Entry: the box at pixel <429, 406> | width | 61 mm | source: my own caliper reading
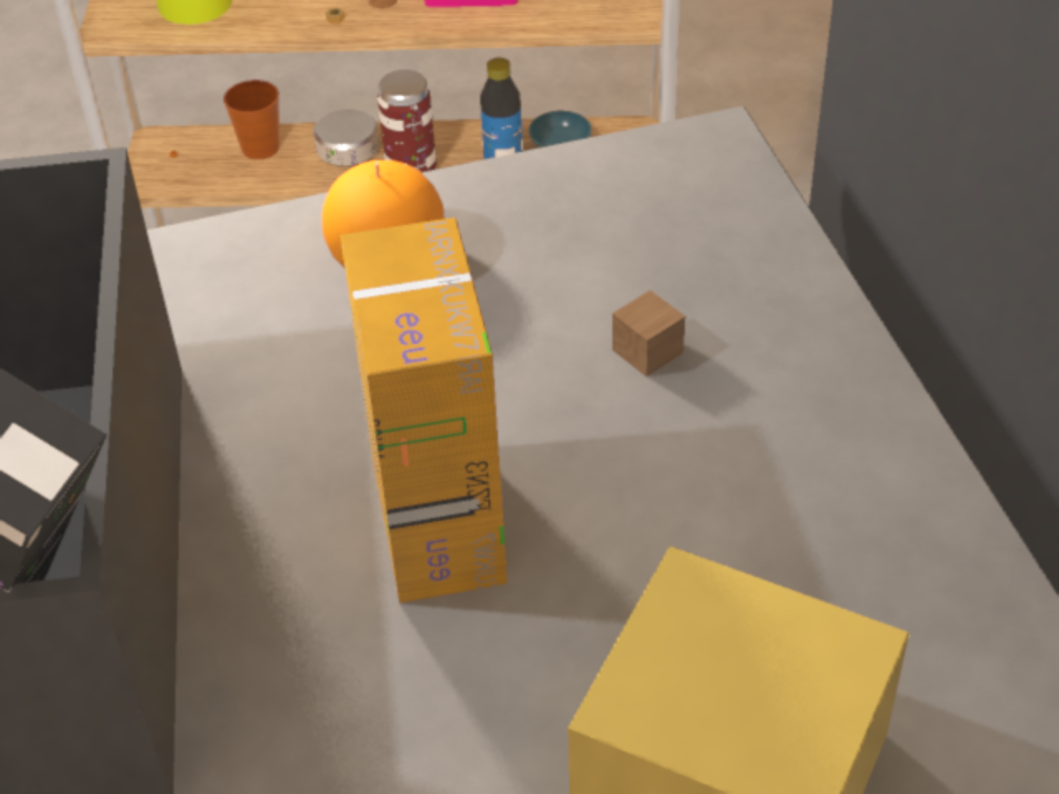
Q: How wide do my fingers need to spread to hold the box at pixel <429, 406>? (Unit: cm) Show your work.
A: Physical size ≈ 6.1 cm (given)
So the width is 6.1 cm.
